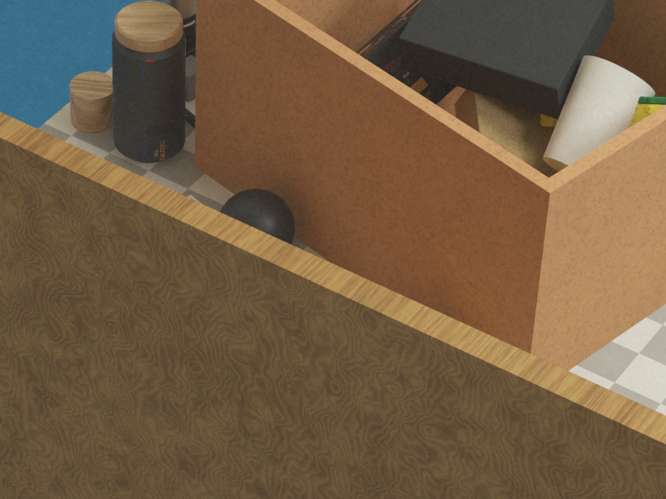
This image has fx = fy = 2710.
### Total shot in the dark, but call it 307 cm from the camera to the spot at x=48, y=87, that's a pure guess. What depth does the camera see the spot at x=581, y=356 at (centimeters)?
223 cm

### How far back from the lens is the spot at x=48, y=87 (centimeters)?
380 cm

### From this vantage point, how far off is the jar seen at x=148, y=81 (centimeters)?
234 cm

